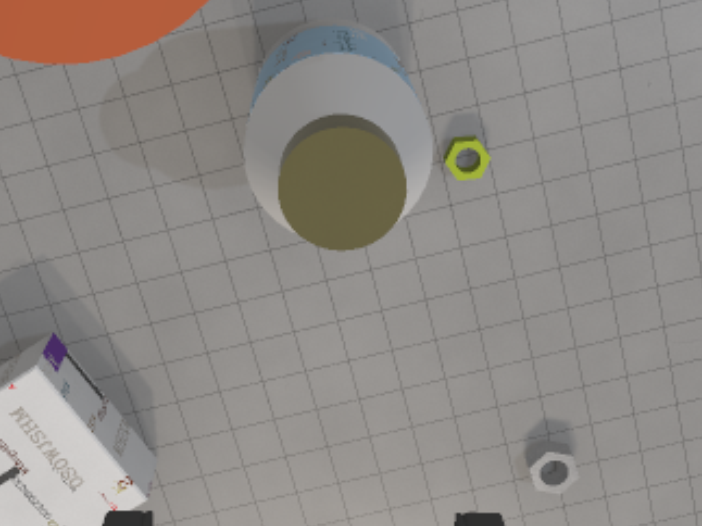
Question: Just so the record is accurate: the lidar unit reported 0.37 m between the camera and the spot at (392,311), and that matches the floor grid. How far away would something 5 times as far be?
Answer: 1.85 m

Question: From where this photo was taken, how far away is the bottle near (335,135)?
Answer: 0.242 m

